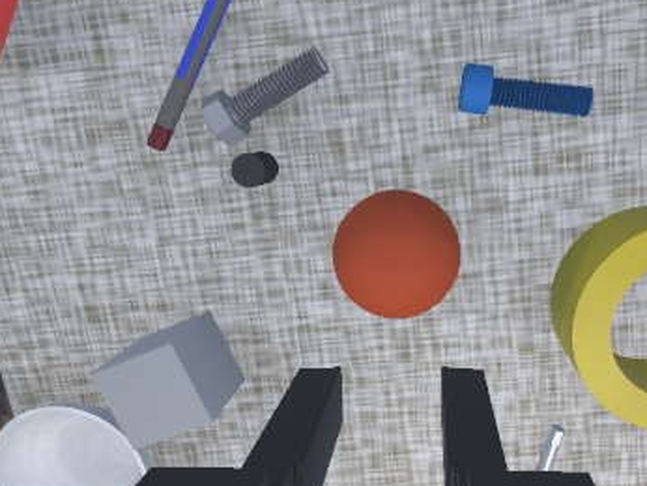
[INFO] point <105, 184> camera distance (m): 0.32
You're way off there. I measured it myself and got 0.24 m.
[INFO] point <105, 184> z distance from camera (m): 0.24
